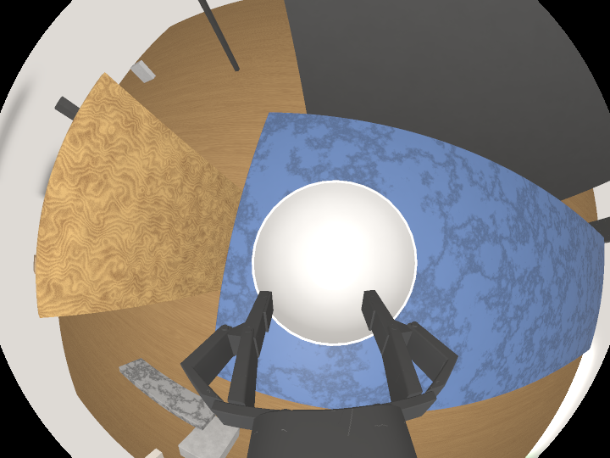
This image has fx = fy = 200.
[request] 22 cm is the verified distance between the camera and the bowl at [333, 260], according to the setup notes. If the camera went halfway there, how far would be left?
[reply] 11 cm
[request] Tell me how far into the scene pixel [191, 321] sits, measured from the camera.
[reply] 88.5 cm
